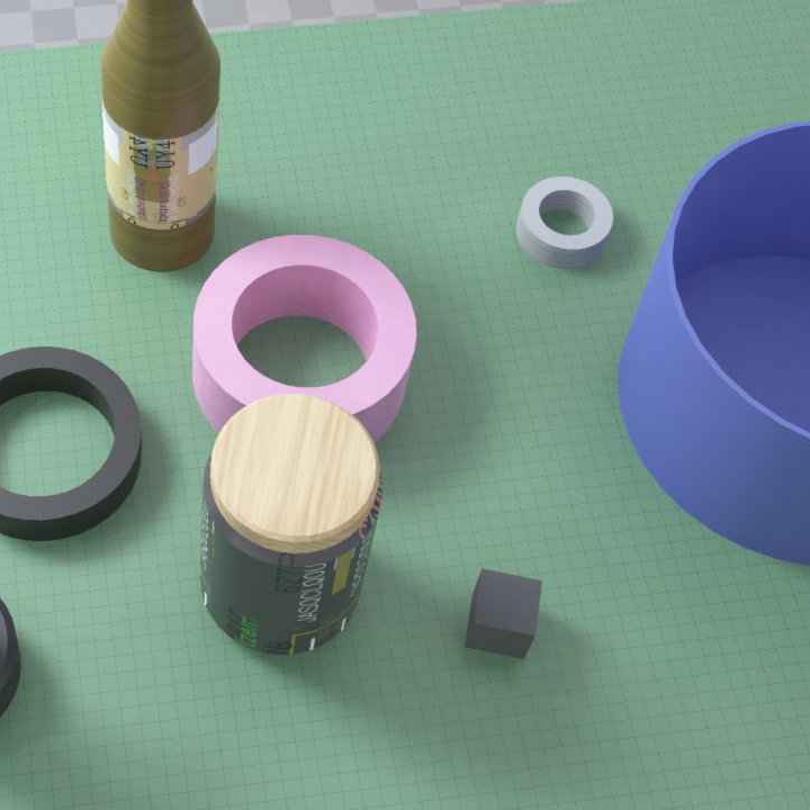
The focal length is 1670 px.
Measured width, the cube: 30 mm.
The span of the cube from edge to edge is 30 mm.
